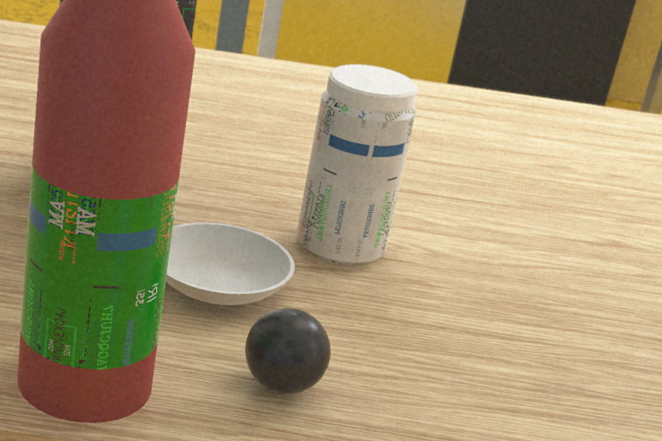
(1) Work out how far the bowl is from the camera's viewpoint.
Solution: It's roughly 0.938 metres from the lens.
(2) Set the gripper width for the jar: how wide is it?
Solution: It's about 0.073 metres across.
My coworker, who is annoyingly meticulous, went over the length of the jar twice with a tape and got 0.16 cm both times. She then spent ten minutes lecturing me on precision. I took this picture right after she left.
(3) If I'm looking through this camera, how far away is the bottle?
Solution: Around 0.664 metres.
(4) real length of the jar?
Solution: That 0.16 cm doesn't fit this picture. I'd estimate 0.161 metres.
